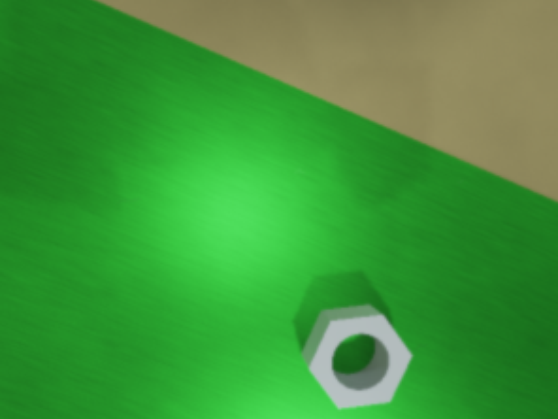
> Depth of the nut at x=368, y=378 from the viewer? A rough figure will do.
Approximately 20 cm
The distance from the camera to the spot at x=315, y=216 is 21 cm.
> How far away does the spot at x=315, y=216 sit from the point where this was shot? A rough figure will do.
21 cm
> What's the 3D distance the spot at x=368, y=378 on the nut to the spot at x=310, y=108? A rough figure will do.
Approximately 10 cm
